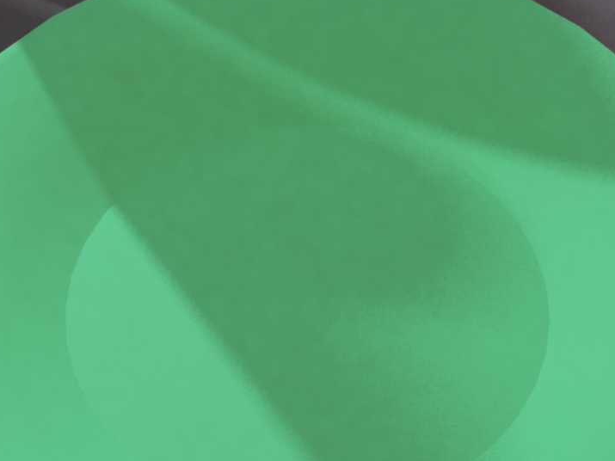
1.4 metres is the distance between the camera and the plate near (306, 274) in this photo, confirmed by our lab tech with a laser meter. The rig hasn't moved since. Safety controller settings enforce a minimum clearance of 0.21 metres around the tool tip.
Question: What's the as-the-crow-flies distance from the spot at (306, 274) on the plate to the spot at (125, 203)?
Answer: Roughly 0.06 metres

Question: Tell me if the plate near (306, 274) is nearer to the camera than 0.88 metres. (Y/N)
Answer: N

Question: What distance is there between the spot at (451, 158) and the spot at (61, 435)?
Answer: Roughly 0.16 metres

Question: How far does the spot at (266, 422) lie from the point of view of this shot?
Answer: Roughly 1.37 metres

